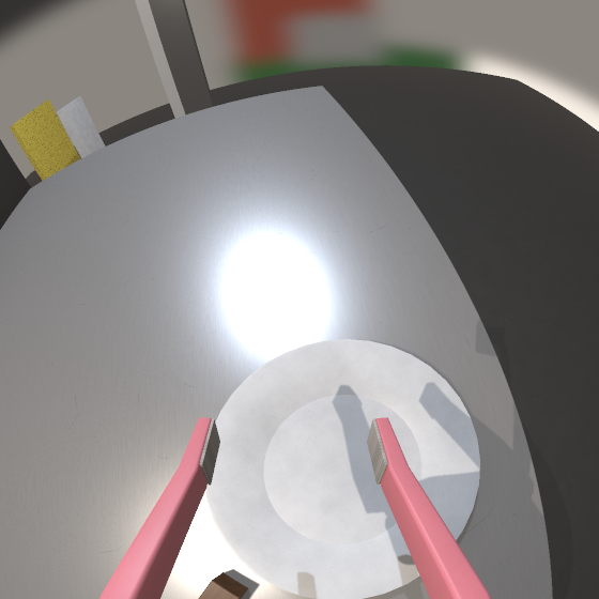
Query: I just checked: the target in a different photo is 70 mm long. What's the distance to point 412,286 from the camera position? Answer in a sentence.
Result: Measured from the camera, point 412,286 is 297 mm away.
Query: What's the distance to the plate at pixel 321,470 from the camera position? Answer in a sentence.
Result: The camera sees the plate at pixel 321,470 at a depth of 206 mm.
